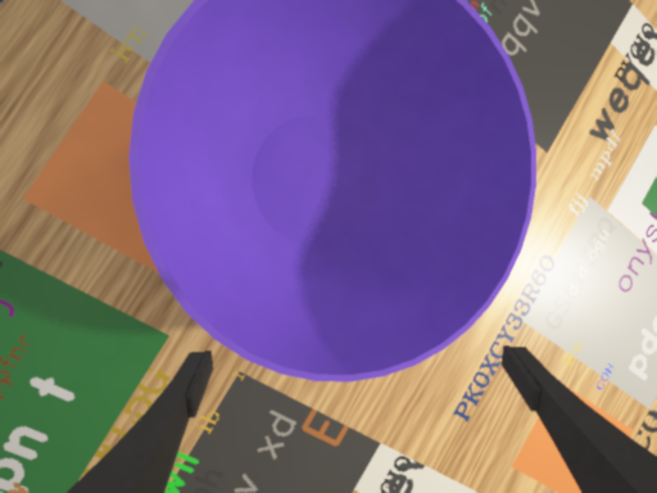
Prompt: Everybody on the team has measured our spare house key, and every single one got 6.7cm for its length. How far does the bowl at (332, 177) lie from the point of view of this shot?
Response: Approximately 25.8cm

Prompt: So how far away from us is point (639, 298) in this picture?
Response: Approximately 34cm

